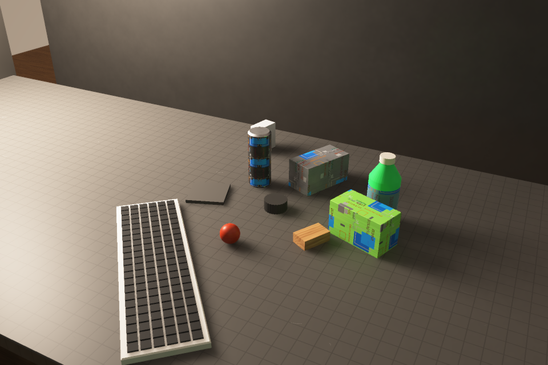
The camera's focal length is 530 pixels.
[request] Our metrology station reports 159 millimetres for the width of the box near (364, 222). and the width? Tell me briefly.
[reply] In reality, the box near (364, 222) is 159 millimetres wide.
